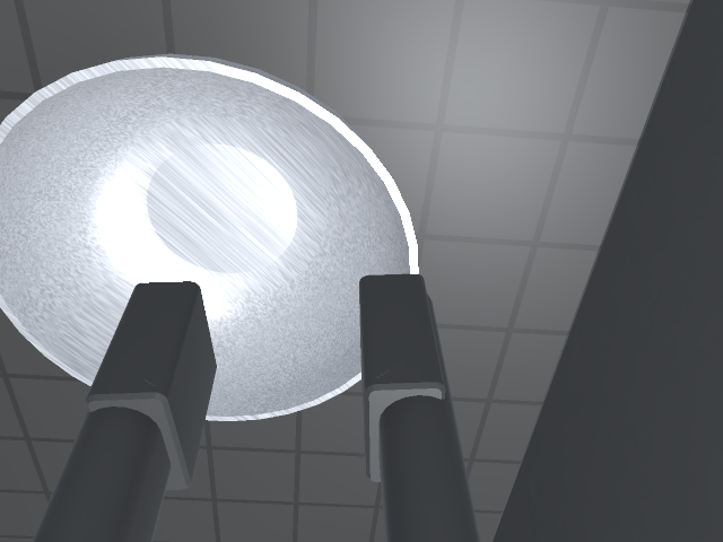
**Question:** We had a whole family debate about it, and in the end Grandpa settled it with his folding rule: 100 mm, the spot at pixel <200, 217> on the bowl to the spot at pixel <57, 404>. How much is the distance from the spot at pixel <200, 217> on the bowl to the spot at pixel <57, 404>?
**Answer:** 100 mm.

